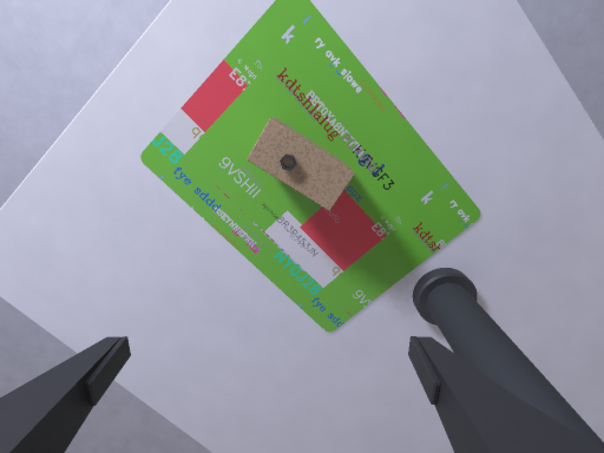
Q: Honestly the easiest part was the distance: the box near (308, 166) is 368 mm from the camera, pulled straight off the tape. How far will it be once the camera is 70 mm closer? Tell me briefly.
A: Going by the figure you gave, it's 298 mm.
